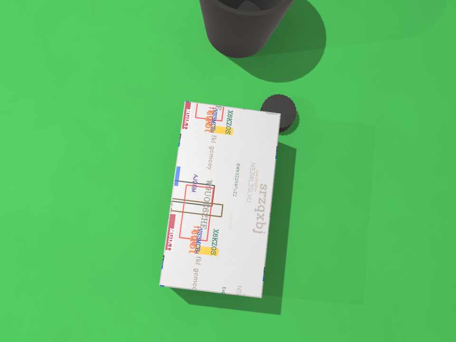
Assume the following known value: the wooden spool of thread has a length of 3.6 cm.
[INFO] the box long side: 12.4 cm
